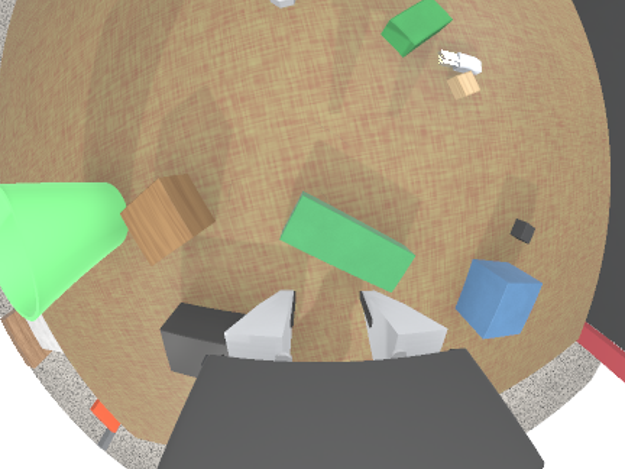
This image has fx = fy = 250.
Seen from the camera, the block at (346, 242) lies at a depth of 0.165m.
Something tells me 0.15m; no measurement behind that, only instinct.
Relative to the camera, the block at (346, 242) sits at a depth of 0.165m.
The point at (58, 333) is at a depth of 0.226m.
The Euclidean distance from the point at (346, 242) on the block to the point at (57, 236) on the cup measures 0.187m.
